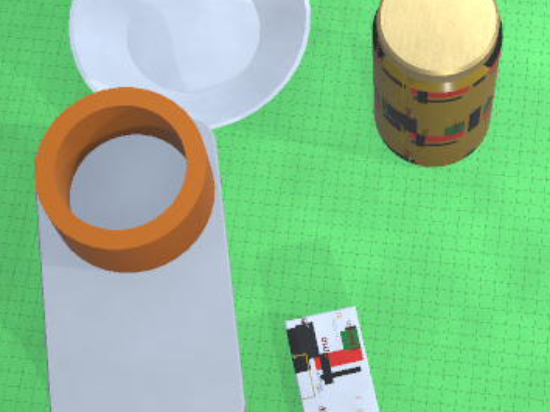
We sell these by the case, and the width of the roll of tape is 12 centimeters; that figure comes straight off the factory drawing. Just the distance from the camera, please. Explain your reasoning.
Actual span ~ 12.0 cm (given)
Endpoints: (48, 219), (202, 141)
Span in pixels = sqrt((202 - 48)**2 + (219 - 141)**2) = 173 px
Focal length ~ 1620 px
Distance from the camera = focal length * actual span / span in pixels = 1620 * 12.0 / 173 = 112.4 cm
